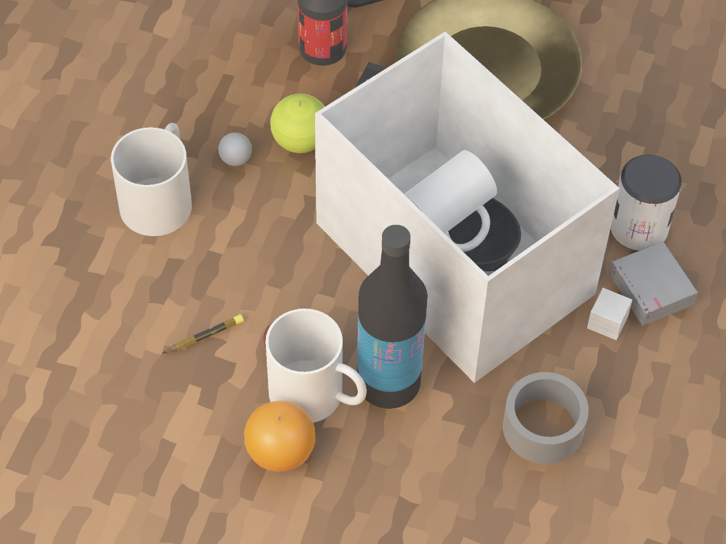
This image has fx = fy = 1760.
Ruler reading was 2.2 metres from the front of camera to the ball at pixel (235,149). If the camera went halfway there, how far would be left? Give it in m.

1.1 metres

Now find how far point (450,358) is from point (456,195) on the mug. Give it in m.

~0.2 metres

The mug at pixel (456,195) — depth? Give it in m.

~2.03 metres

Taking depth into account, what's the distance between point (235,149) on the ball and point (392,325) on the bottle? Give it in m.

~0.42 metres

